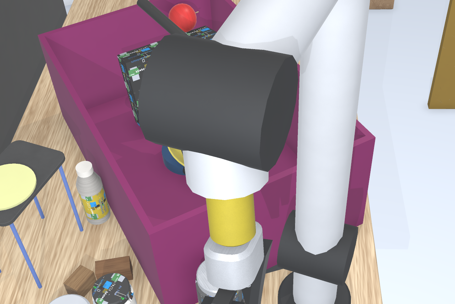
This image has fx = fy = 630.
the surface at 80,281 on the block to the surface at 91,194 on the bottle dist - 16.2 centimetres.
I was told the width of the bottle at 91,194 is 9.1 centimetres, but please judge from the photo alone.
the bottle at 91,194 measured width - 4.5 centimetres.
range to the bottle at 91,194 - 115.6 centimetres.
